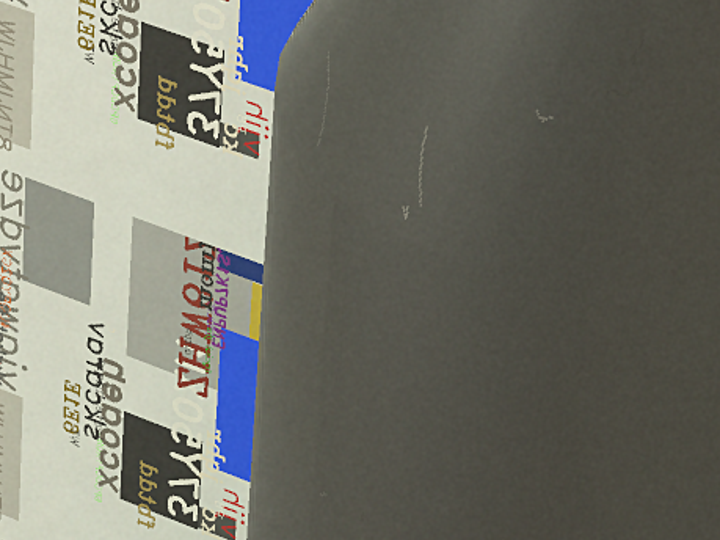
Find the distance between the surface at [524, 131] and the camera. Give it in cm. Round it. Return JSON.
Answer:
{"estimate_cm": 47}
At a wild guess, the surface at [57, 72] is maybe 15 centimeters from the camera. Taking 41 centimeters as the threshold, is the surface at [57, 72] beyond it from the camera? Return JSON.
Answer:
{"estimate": true}
